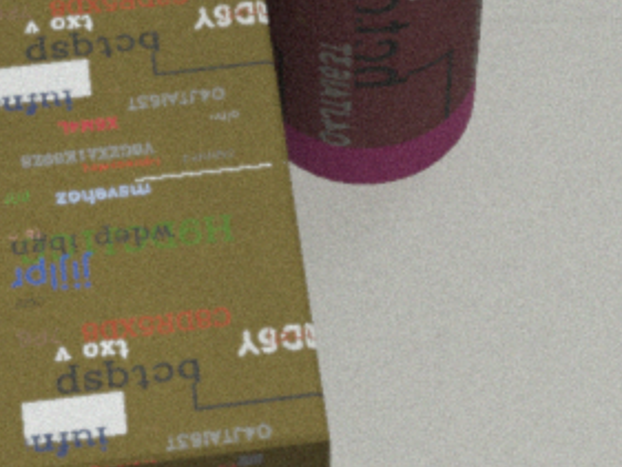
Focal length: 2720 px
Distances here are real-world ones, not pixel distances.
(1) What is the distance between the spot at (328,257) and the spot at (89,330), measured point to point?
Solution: 23 cm
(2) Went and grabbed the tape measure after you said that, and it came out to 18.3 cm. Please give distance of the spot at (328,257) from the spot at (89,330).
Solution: 18.3 cm
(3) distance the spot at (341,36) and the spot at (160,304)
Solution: 15.6 cm
